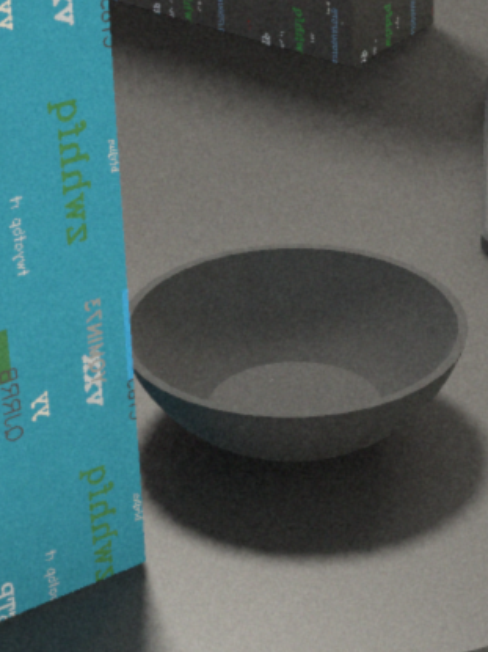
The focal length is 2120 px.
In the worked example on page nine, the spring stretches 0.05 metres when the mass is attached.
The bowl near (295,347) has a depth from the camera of 0.685 metres.
